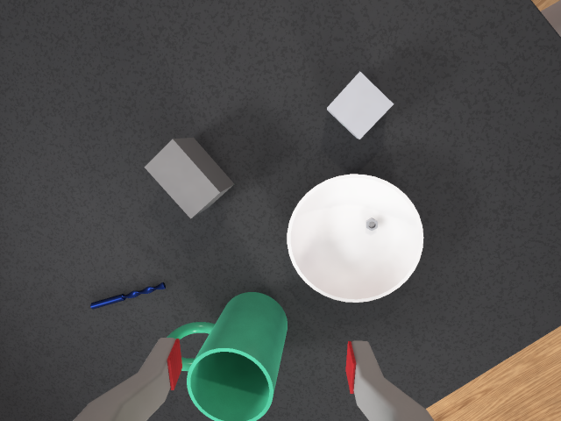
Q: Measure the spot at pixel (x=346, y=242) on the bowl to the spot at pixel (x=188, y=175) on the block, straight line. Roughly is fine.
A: 15 cm.
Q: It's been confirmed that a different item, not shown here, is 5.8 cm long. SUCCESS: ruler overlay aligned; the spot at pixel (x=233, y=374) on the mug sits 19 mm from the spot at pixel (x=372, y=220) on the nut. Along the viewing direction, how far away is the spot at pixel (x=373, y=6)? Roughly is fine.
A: 29 cm.
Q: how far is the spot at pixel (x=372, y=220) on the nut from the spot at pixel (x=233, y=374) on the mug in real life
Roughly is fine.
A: That 19 mm doesn't fit this picture. I'd estimate 19 cm.
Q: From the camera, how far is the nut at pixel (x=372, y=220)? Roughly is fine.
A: 32 cm.
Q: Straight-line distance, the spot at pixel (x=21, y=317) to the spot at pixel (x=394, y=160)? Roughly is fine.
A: 43 cm.
